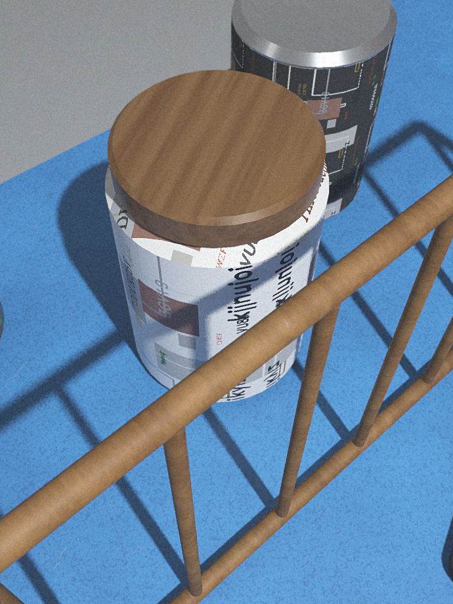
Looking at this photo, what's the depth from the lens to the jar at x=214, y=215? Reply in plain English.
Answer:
Roughly 22.4 centimeters from the viewpoint.
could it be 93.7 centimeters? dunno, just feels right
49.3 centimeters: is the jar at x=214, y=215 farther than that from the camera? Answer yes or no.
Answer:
no
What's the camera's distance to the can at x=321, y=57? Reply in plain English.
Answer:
The depth is 29.9 centimeters.
